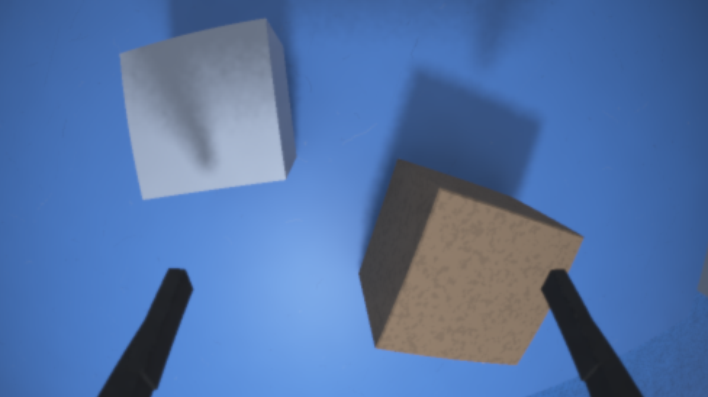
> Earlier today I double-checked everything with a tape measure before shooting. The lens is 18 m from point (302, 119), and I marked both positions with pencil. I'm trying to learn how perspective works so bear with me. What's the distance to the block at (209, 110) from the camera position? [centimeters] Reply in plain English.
Somewhere near 11.9cm.
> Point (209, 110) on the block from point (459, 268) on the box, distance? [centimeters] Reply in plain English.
11.2cm or so.
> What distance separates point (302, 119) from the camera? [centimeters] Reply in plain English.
18 m can't be right. It looks like about 18.2cm.
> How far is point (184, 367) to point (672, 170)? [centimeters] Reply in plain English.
About 42.7cm.
